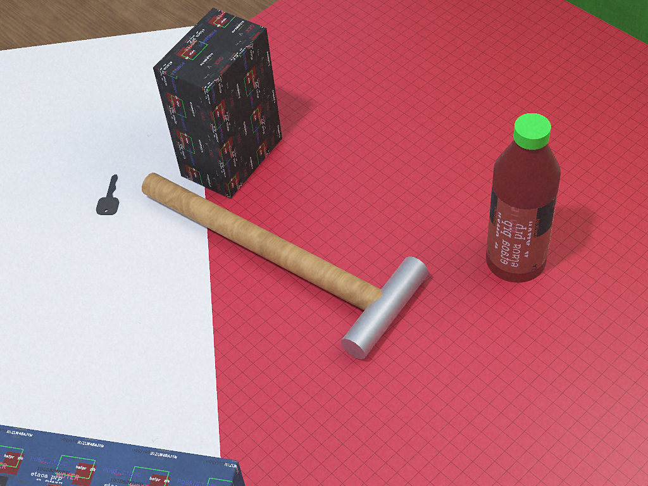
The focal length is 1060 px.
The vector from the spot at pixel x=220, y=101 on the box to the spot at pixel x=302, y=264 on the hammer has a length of 17.4 centimeters.
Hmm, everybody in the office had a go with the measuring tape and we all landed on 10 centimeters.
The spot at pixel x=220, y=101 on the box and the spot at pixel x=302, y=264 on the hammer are 10 centimeters apart.
